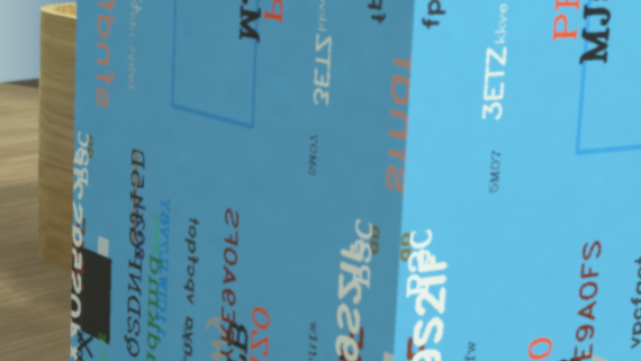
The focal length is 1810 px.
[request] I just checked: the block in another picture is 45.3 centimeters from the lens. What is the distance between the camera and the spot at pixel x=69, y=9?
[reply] I'd estimate 49 centimeters.
